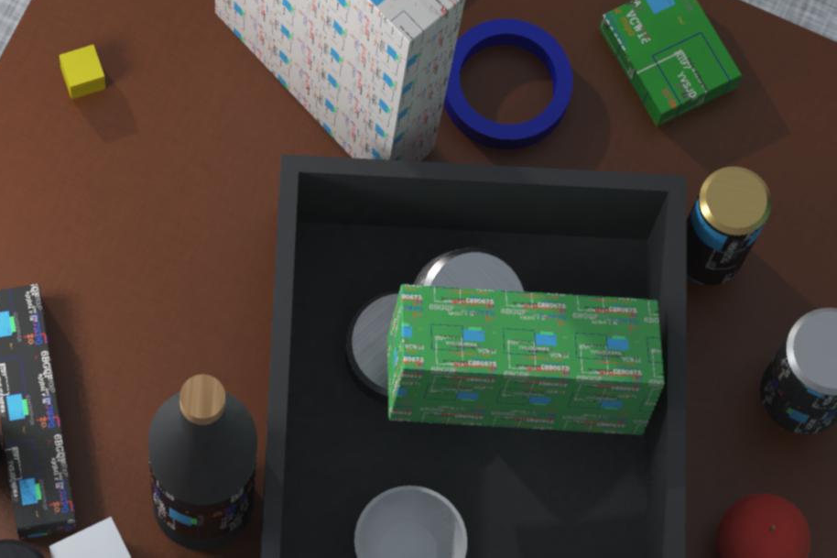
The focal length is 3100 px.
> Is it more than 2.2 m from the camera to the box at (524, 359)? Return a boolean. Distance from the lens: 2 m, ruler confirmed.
false
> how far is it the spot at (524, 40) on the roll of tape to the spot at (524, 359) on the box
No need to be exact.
0.3 m
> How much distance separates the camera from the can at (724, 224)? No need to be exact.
2.1 m
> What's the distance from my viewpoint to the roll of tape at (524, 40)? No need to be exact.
2.2 m
